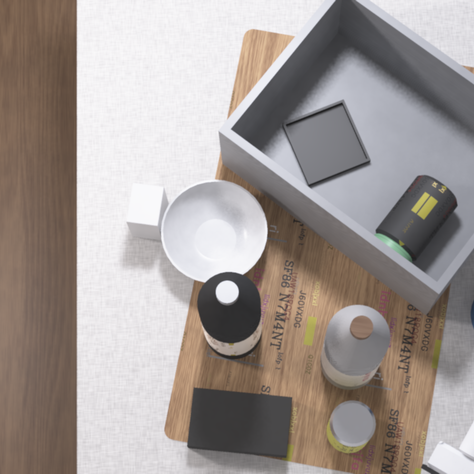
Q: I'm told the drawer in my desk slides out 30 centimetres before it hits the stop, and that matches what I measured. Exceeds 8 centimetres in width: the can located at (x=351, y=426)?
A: nope
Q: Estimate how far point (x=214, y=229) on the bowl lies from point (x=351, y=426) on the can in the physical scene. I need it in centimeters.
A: 40 centimetres
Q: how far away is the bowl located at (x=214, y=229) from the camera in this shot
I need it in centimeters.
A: 216 centimetres
